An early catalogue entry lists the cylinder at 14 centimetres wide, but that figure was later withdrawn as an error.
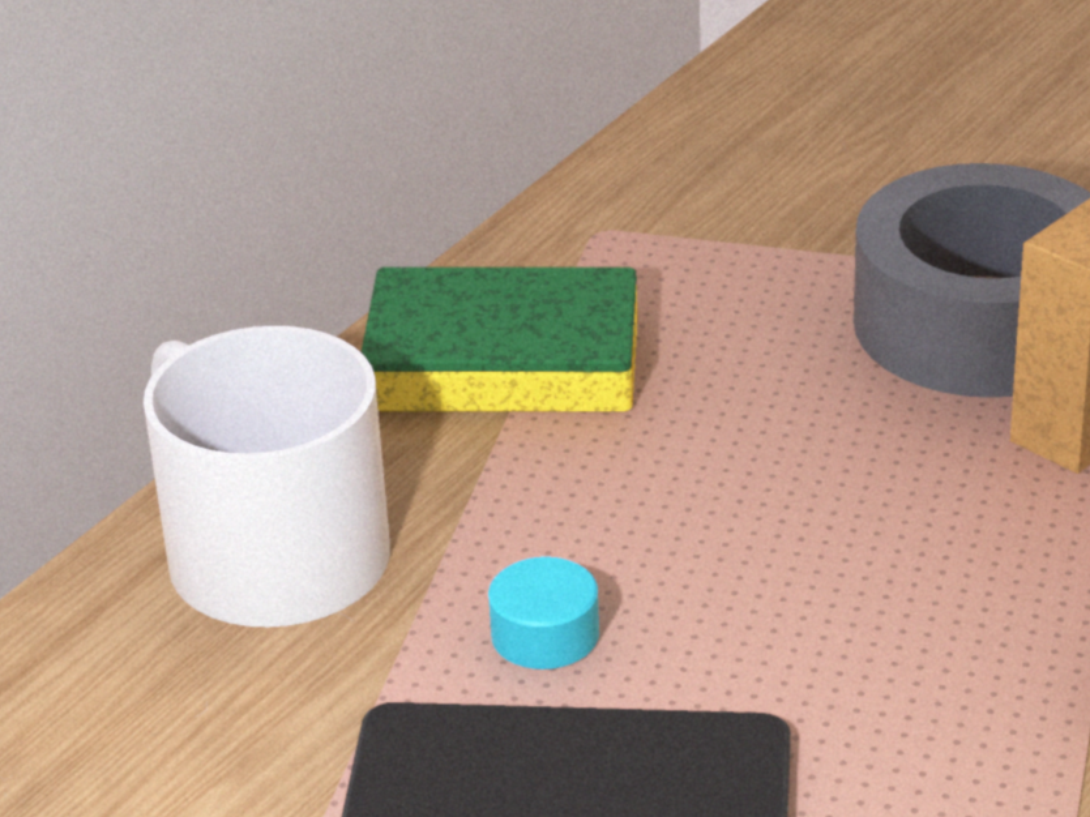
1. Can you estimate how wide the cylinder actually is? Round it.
4 centimetres
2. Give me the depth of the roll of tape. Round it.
128 centimetres
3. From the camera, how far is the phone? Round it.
102 centimetres
